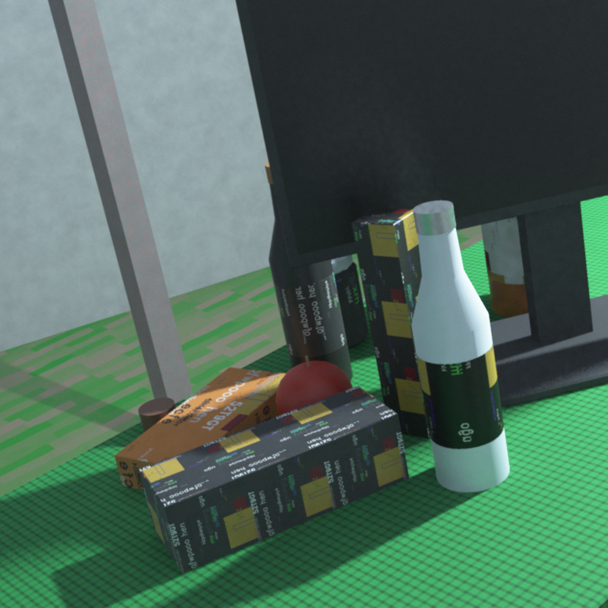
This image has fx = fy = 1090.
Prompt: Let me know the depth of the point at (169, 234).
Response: About 383.1 centimetres

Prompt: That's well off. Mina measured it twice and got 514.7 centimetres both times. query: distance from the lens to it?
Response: 514.7 centimetres

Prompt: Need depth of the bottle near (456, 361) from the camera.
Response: About 111.7 centimetres

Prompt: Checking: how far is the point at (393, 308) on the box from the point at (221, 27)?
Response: About 395.7 centimetres

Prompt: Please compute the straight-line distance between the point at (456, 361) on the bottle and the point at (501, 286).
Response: About 46.8 centimetres

